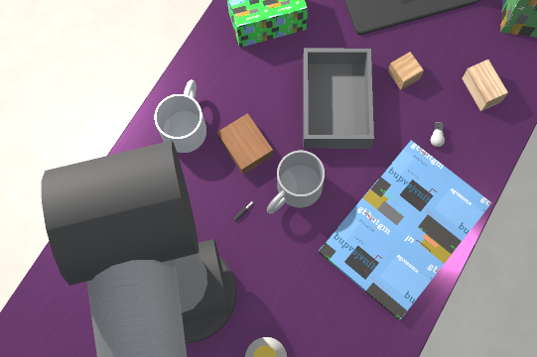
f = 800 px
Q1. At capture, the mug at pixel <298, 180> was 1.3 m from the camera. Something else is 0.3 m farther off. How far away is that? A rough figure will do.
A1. 1.6 m.

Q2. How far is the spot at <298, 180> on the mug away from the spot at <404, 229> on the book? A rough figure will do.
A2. 0.2 m.

